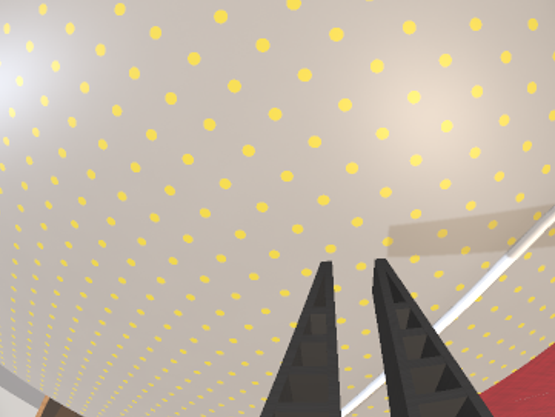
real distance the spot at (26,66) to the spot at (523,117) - 19.2 centimetres
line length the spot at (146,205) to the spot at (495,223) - 14.4 centimetres
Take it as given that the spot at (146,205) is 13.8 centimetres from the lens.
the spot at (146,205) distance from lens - 13.8 centimetres
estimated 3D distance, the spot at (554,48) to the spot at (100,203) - 18.8 centimetres
